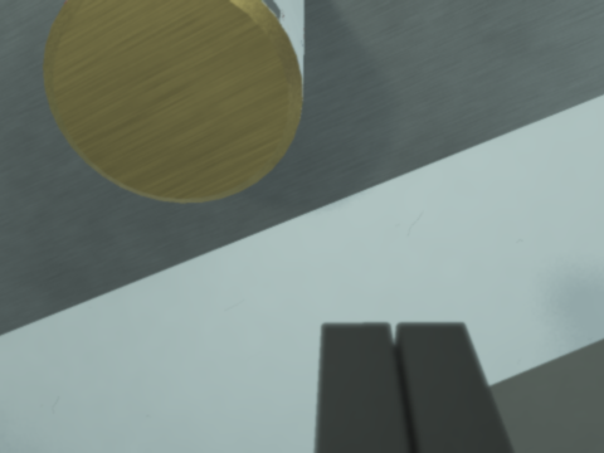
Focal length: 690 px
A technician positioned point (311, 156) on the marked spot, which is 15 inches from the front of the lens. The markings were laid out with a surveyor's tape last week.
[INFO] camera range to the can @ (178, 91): 9 inches
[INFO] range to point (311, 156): 15 inches
